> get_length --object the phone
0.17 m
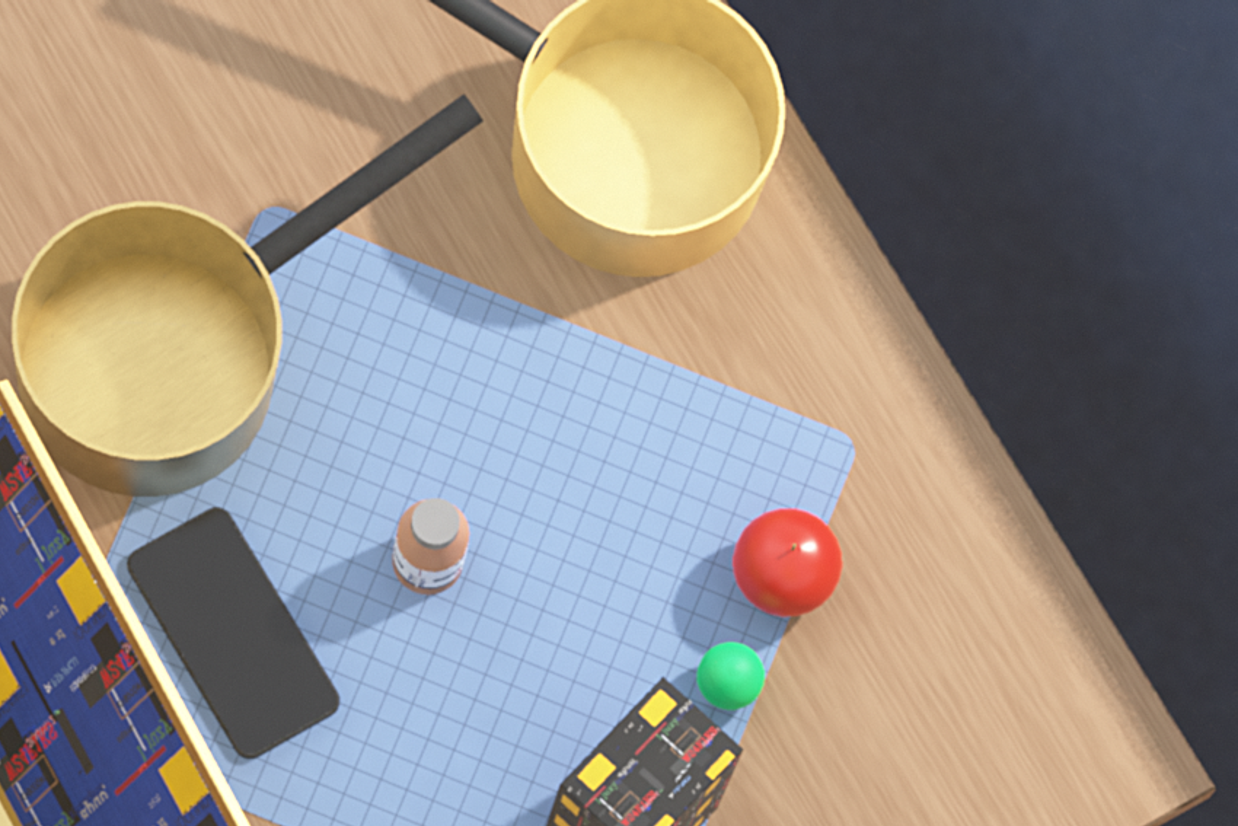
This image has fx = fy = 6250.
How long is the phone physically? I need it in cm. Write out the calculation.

Real span ~ 17.0 cm (as stated)
Answer: 17.0 cm
